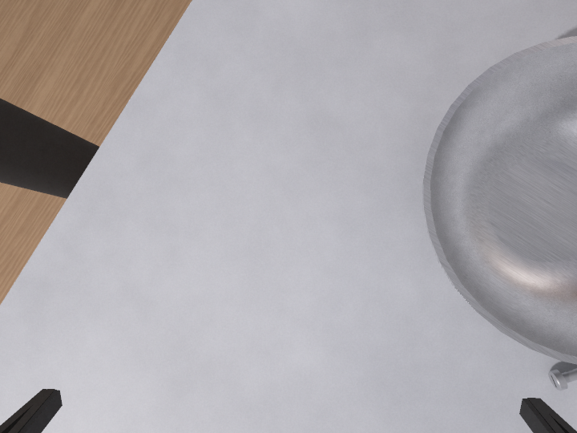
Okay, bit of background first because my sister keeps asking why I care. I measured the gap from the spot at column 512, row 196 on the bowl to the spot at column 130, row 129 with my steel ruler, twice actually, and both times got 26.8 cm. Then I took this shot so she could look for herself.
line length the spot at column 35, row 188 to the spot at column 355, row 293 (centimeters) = 53
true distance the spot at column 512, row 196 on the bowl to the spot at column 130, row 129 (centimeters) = 26.8
